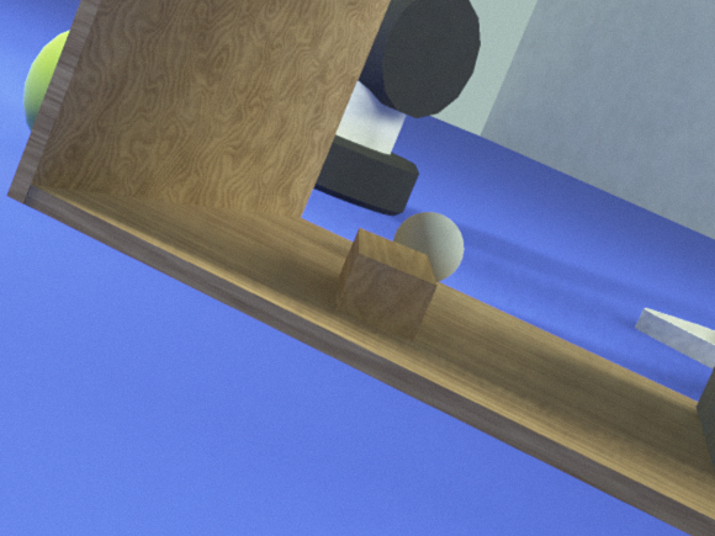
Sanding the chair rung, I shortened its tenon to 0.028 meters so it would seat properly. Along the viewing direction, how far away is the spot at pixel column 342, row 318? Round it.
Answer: 0.45 meters
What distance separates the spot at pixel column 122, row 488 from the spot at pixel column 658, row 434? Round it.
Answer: 0.27 meters
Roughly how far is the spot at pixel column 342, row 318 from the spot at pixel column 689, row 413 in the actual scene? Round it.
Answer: 0.17 meters
